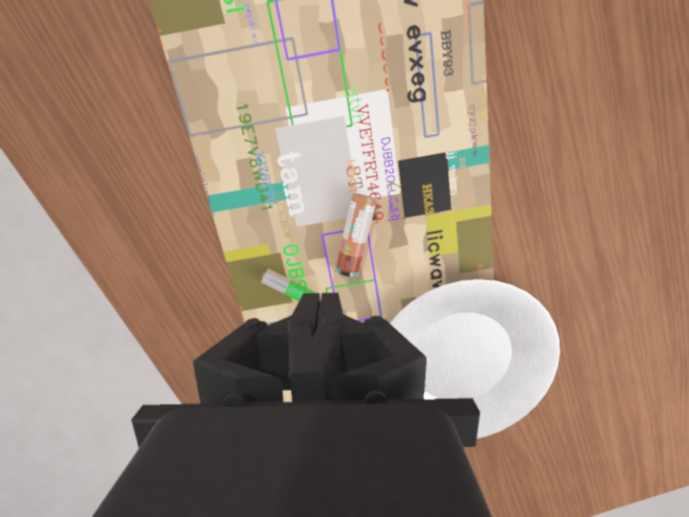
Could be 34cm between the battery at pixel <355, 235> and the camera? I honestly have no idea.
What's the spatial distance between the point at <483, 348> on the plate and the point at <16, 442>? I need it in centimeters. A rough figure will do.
It comes to 179cm.
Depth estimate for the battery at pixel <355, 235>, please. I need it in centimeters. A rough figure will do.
Maybe 27cm.
